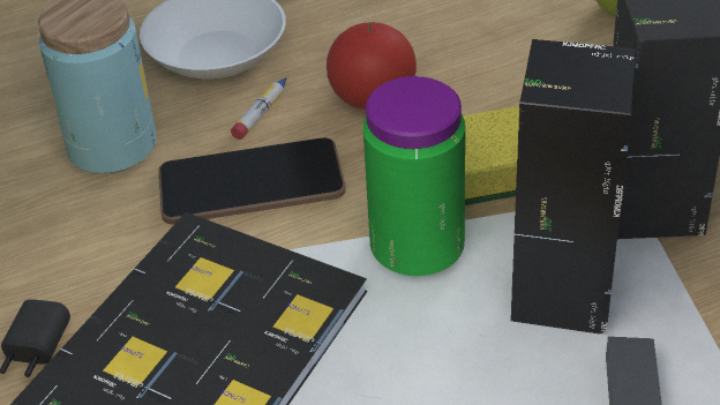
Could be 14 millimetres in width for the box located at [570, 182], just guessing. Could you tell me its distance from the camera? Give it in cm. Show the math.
True size ≈ 6.7 cm
Edges: (516, 181), (622, 191)
Apparent size = √((622 − 516)² + (191 − 181)²) = 106 px
Focal length ≈ 1190 px
Depth = focal length × true size / apparent size = 1190 × 6.7 / 106 = 75.2 cm
